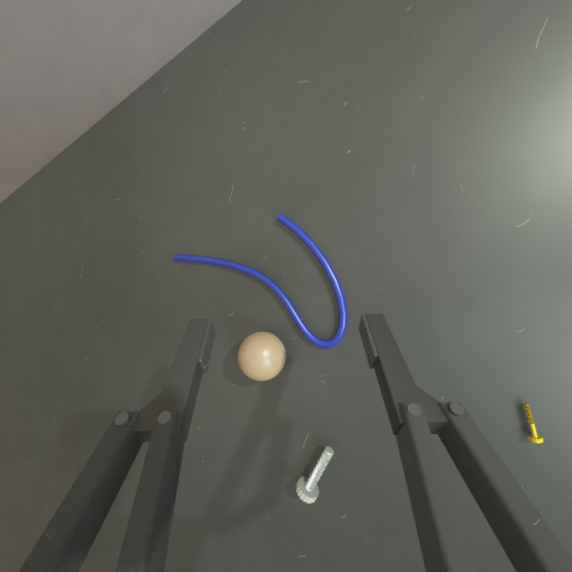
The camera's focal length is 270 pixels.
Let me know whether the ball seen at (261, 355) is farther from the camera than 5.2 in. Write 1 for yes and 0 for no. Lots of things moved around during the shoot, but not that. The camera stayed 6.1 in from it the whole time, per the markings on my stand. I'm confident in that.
1.
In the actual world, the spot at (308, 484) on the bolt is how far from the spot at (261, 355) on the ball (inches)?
3.5 in.
